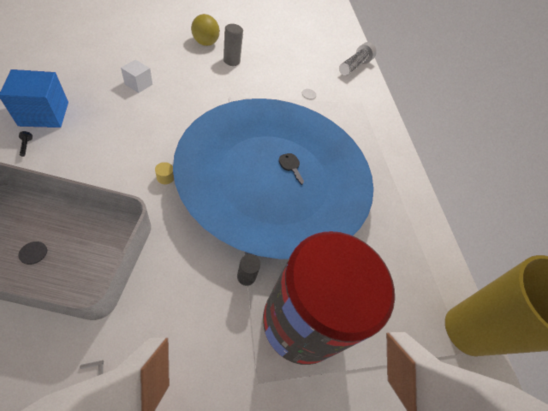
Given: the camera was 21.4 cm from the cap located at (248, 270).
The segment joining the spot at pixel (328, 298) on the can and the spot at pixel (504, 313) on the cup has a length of 11.5 cm.
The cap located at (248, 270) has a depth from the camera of 21.4 cm.
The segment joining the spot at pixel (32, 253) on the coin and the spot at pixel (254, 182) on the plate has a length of 16.5 cm.
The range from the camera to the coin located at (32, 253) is 21.7 cm.
